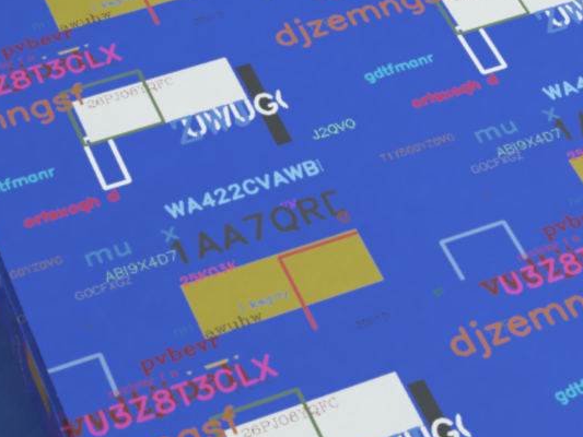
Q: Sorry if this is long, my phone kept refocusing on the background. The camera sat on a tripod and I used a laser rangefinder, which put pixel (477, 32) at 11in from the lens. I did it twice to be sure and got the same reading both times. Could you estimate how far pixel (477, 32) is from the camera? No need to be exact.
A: 11in
